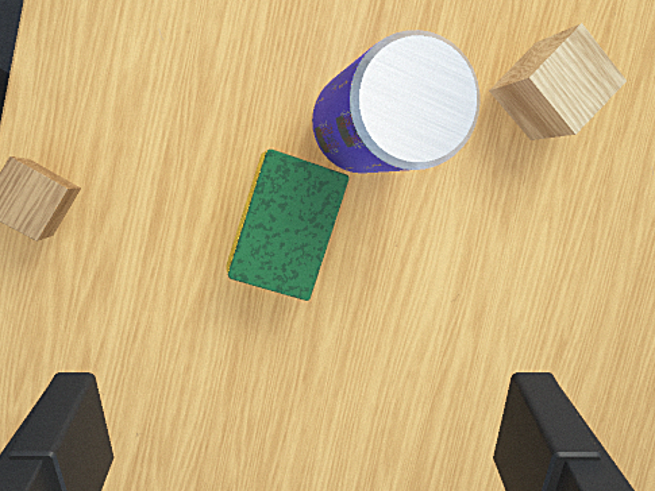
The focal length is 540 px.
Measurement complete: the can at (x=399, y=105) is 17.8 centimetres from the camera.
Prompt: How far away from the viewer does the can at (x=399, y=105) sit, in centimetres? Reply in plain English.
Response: The depth of the can at (x=399, y=105) is 17.8 centimetres.

